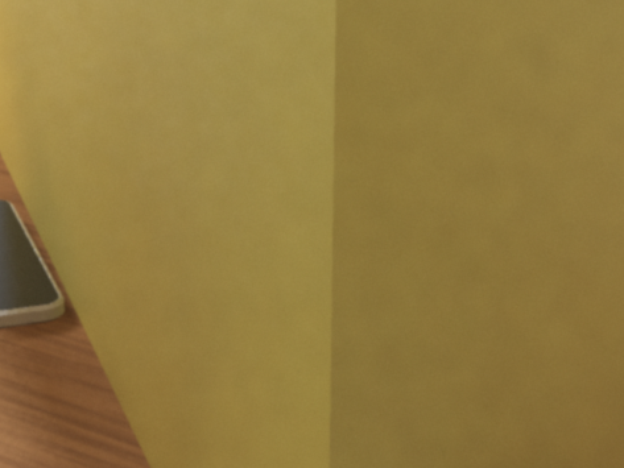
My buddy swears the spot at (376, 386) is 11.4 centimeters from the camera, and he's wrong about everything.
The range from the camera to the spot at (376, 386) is 28.5 centimeters.
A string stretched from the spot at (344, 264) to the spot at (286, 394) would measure 5 centimeters.
